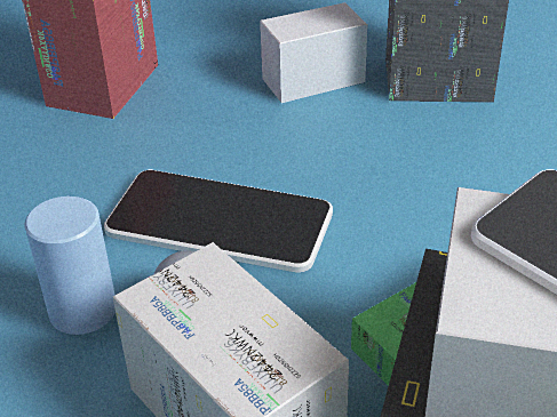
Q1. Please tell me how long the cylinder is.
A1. 3.4 in, roughly.

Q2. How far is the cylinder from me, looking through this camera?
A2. 20.9 in from the camera.

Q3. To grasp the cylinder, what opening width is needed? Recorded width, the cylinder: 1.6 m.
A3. It looks closer to 1.6 in, so I'd double-check that 1.6 m.

